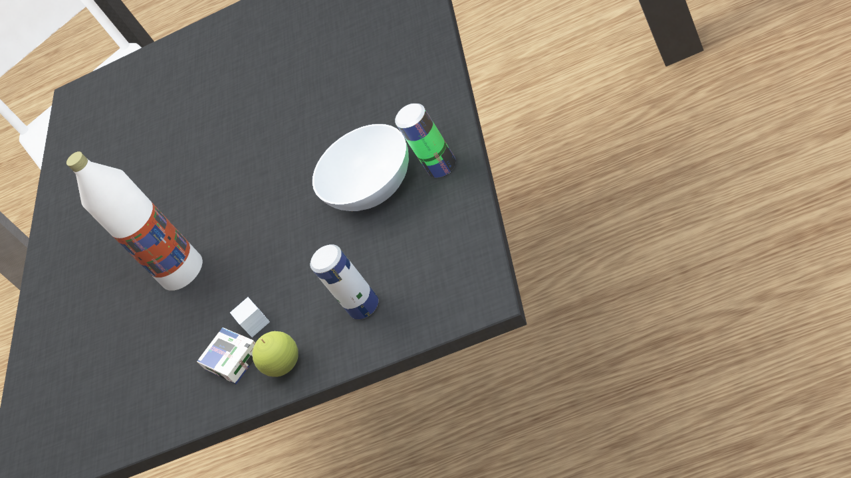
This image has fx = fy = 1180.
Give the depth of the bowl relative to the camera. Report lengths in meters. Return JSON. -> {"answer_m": 2.07}
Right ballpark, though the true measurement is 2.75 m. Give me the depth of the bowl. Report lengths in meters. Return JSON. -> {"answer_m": 2.75}
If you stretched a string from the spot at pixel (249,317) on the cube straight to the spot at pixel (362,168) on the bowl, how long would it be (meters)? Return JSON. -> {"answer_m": 0.46}
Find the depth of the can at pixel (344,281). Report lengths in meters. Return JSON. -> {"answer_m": 2.37}
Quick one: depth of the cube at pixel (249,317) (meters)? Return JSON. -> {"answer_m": 2.54}
